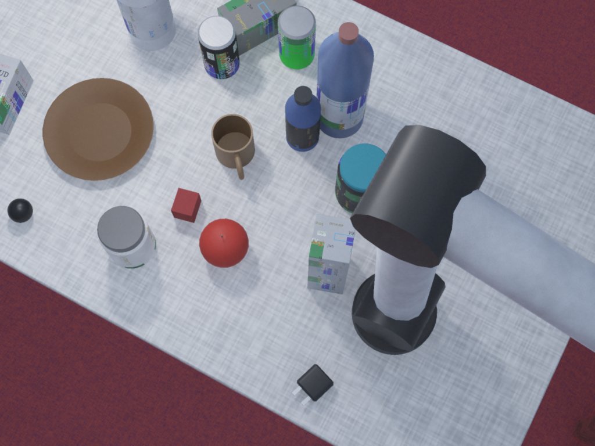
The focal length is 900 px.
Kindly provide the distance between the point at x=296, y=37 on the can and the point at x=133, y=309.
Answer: approx 0.54 metres
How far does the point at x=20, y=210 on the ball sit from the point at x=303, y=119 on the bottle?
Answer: Straight line: 0.51 metres.
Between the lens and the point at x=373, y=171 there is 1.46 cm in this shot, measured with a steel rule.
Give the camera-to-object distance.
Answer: It looks closer to 1.46 metres, so I'd double-check that 1.46 cm.
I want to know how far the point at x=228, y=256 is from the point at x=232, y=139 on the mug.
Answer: ~0.24 metres
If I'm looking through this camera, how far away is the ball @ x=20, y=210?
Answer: The depth is 1.53 metres.
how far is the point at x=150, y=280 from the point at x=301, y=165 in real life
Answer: Roughly 0.33 metres in a straight line.
